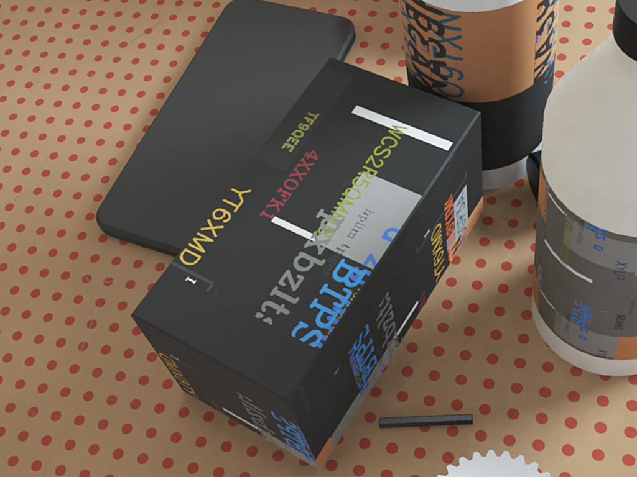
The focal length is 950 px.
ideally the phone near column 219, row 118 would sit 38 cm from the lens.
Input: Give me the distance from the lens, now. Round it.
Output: 47 cm.
